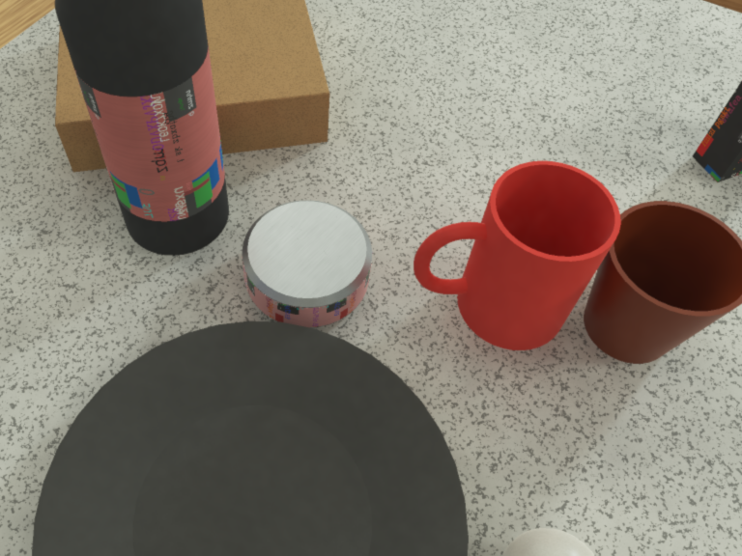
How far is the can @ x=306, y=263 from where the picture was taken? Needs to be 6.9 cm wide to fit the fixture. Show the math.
Physical span ≈ 8.3 cm
Edges: (241, 252), (369, 273)
Apparent span = √((369 - 241)² + (273 - 252)²) = 130 px
Focal length ≈ 720 px
Depth = focal length · physical span / apparent span = 720 · 8.3 / 130 = 46.0 cm
